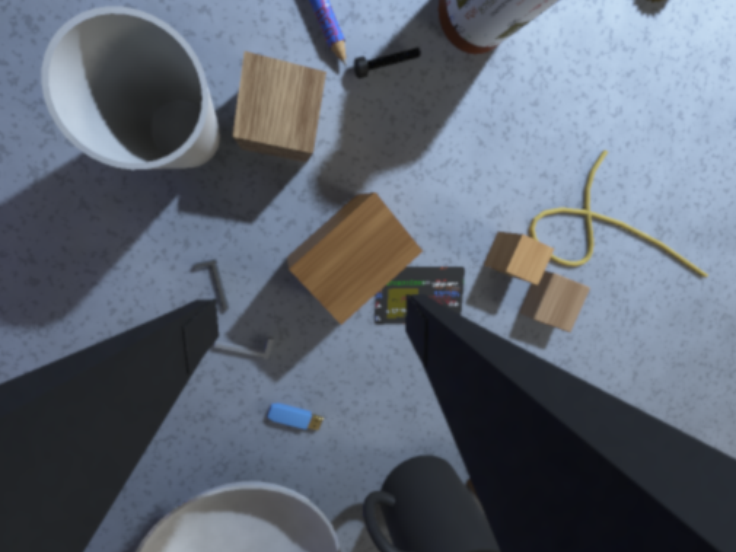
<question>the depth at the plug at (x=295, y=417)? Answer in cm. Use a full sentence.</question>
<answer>The plug at (x=295, y=417) has a depth from the camera of 31.2 cm.</answer>
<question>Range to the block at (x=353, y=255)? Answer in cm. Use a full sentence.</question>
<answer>In camera coordinates, the block at (x=353, y=255) has a depth of 24.2 cm.</answer>
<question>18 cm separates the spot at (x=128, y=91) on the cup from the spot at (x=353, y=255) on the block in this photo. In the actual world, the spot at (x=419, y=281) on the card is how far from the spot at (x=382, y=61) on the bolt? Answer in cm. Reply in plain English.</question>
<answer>Straight-line distance, the spot at (x=419, y=281) on the card to the spot at (x=382, y=61) on the bolt: 18.8 cm.</answer>
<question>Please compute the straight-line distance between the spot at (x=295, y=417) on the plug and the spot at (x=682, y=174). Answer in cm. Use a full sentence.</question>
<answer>Going straight from the spot at (x=295, y=417) on the plug to the spot at (x=682, y=174) covers 45.3 cm.</answer>
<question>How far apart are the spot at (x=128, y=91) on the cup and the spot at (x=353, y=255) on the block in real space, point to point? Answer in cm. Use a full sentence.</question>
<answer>The spot at (x=128, y=91) on the cup and the spot at (x=353, y=255) on the block are 18 cm apart.</answer>
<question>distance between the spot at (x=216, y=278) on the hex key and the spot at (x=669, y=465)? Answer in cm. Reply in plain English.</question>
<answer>Straight-line distance, the spot at (x=216, y=278) on the hex key to the spot at (x=669, y=465): 28 cm.</answer>
